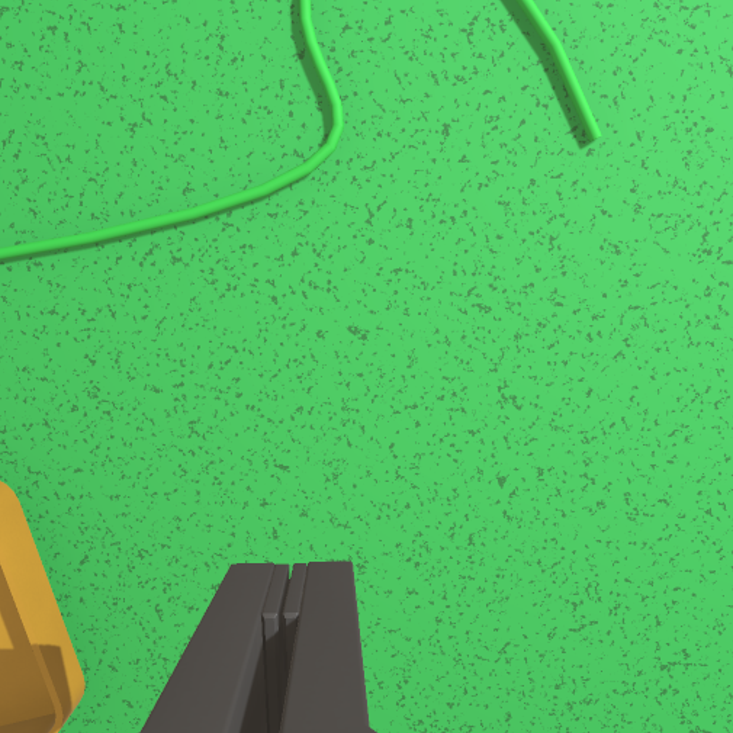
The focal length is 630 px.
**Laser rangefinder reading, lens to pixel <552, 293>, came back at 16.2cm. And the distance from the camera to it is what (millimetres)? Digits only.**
162

